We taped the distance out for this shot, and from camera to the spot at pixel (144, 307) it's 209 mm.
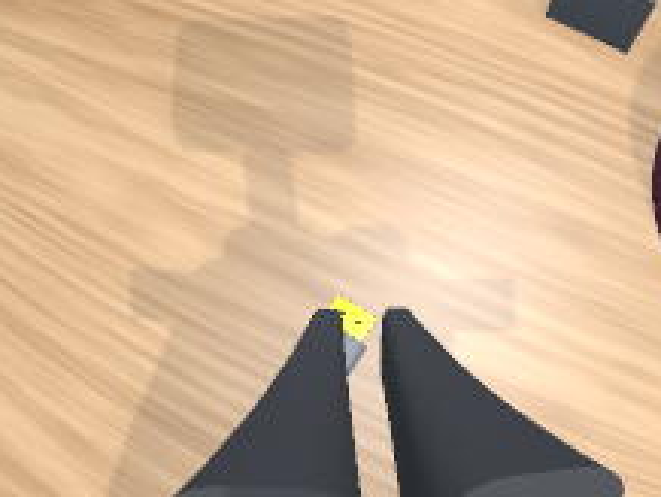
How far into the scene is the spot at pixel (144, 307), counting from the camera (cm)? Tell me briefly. The distance from the camera to the spot at pixel (144, 307) is 20.9 centimetres.
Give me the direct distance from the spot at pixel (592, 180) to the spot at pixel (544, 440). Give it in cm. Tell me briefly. From the spot at pixel (592, 180) to the spot at pixel (544, 440) it is 15.3 centimetres.
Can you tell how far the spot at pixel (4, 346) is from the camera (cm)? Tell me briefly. The camera is separated from the spot at pixel (4, 346) by 21.2 centimetres.
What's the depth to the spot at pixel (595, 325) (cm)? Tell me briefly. Along the camera's viewing axis, the spot at pixel (595, 325) is 19 centimetres out.
